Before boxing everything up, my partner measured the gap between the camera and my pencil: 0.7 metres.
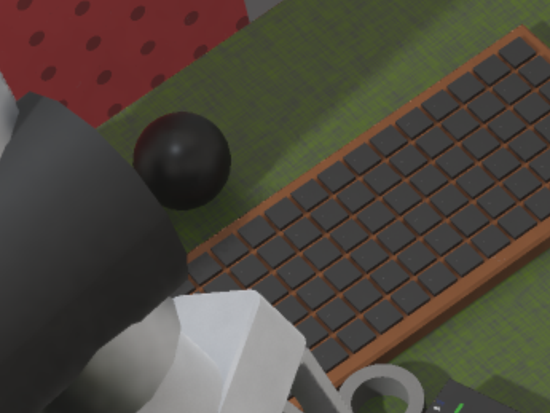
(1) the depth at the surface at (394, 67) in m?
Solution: around 1.9 metres
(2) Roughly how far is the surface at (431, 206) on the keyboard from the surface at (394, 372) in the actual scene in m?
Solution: around 0.1 metres
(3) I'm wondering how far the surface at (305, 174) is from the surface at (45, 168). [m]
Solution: around 0.6 metres
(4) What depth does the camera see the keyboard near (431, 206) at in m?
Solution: around 1.8 metres
